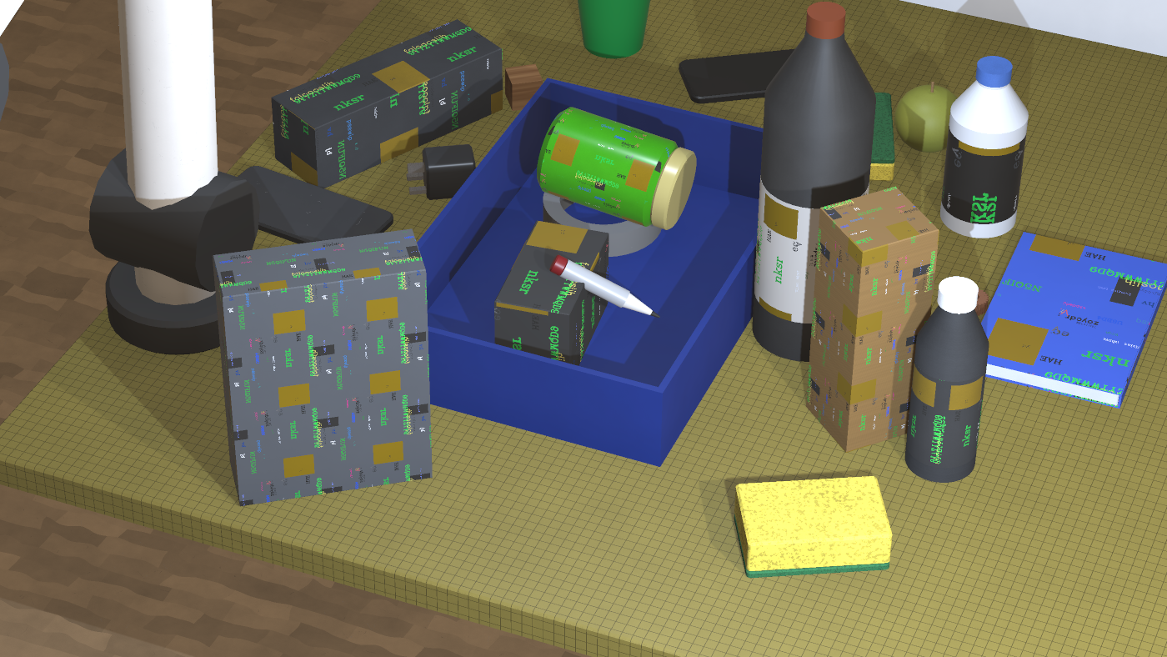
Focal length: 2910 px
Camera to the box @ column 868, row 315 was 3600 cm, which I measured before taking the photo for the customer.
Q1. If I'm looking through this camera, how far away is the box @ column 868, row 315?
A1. It looks closer to 224 cm, so I'd double-check that 3600 cm.

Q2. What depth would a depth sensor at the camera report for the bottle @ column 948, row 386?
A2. About 223 cm from the camera.

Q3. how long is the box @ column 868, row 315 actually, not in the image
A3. It comes to about 21 cm.

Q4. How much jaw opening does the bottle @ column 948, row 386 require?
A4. Approximately 5 cm.

